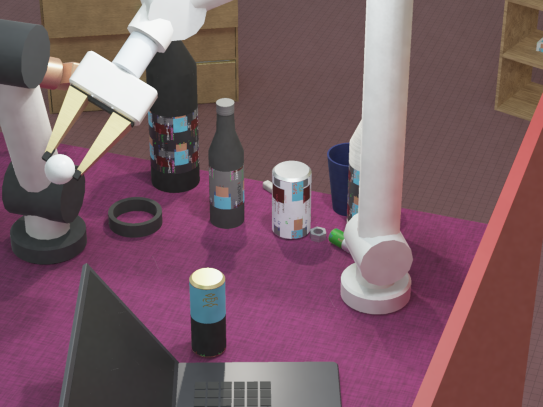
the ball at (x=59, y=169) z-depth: 201 cm
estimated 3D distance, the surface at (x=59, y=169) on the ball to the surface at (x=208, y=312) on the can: 31 cm
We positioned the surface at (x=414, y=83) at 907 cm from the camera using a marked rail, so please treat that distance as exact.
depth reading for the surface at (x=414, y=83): 907 cm
